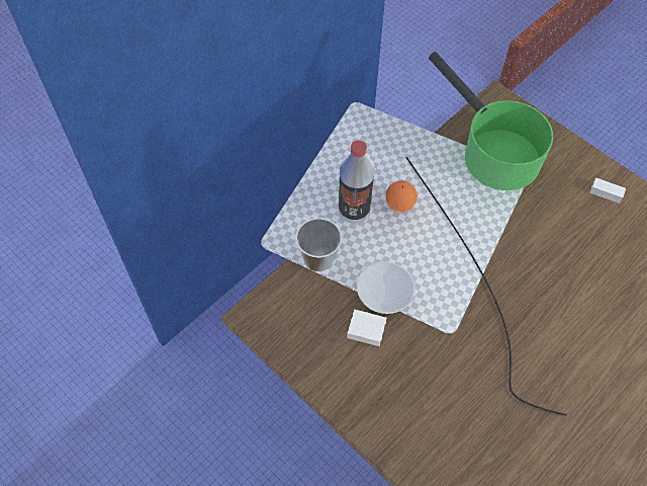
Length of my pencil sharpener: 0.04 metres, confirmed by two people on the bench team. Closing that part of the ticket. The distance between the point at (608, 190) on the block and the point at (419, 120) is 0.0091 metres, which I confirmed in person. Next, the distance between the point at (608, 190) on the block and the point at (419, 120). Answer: That 0.0091 metres doesn't fit this picture. I'd estimate 1.13 metres.
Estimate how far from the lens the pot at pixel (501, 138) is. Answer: It's roughly 1.7 metres from the lens.
